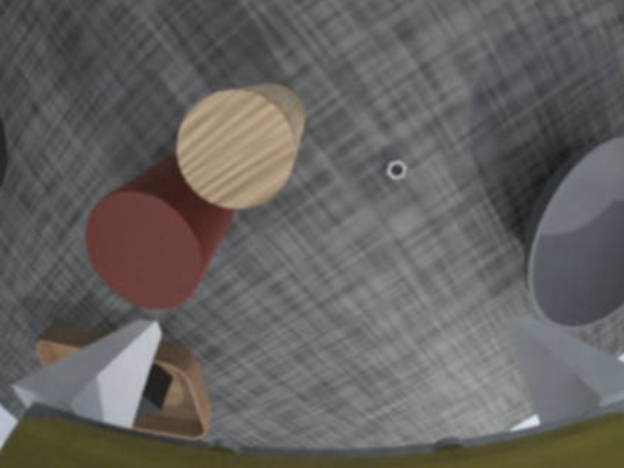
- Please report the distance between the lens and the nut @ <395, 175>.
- The camera is 183 mm from the nut @ <395, 175>.
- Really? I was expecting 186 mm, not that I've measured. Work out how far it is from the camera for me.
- About 183 mm from the camera.
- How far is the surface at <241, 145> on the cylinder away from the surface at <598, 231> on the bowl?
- approx 241 mm
